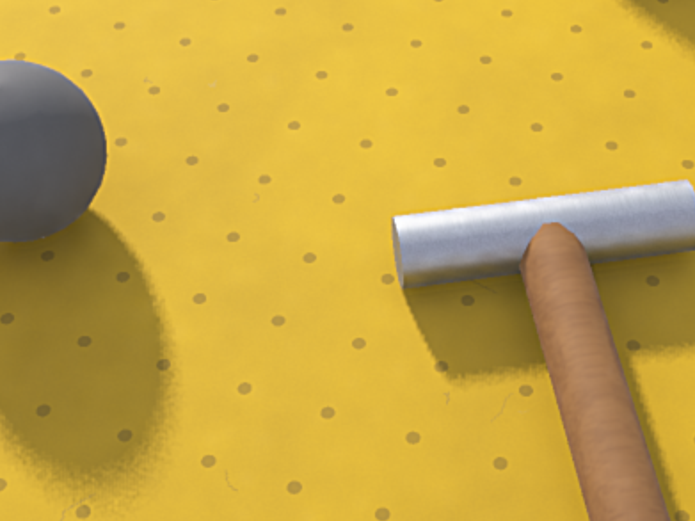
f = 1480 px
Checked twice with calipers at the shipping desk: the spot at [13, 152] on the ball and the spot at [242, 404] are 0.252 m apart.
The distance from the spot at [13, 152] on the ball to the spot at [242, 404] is 0.252 m.
